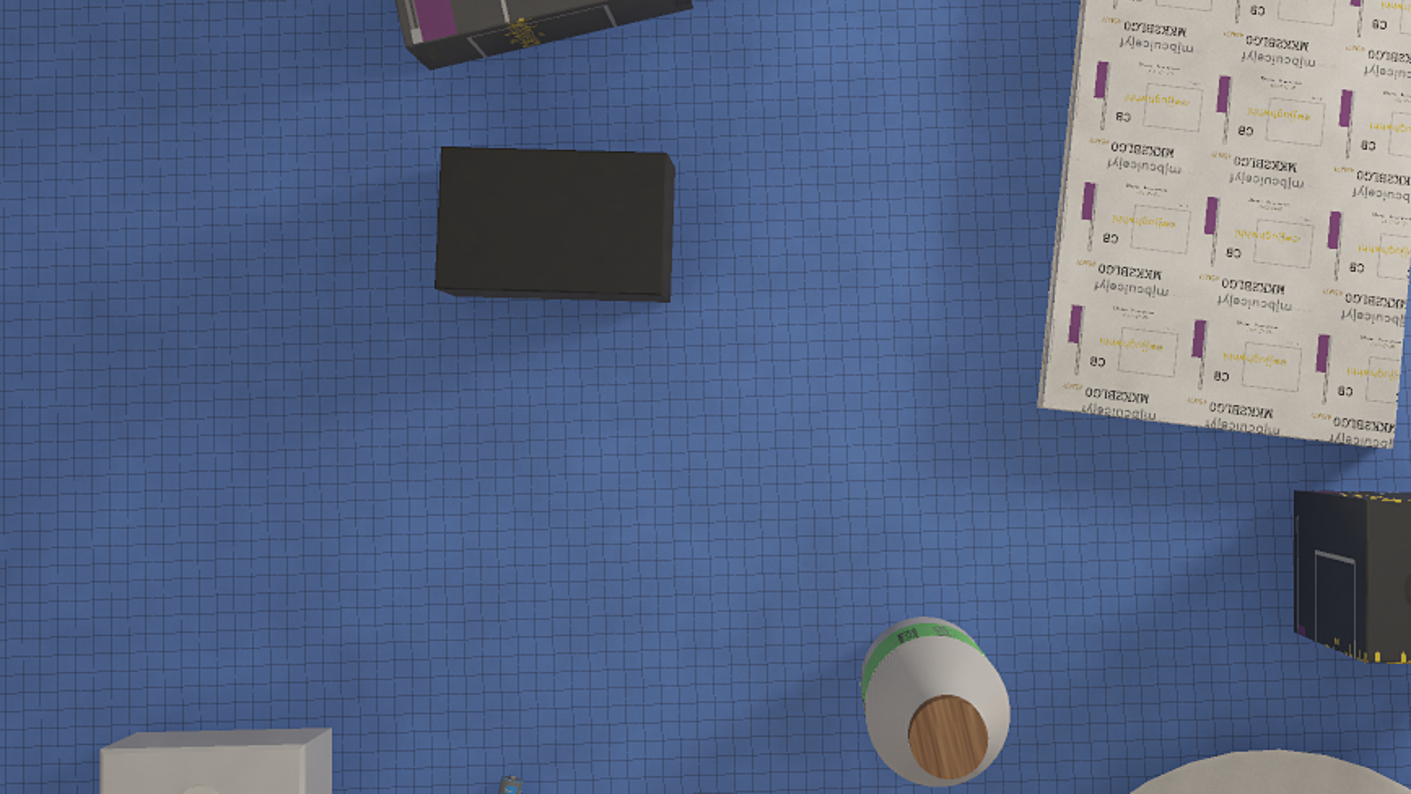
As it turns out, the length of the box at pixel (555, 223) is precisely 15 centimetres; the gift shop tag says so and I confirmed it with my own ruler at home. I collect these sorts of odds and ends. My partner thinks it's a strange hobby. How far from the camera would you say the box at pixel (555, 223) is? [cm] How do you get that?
Real size ≈ 15.0 cm (given)
Opposite edges: (438, 221), (672, 227)
Size in pixels = √((672 − 438)² + (227 − 221)²) = 234 px
Focal length ≈ 2660 px
Distance = focal length × real size ÷ size in pixels = 2660 × 15.0 ÷ 234 = 170.5 cm
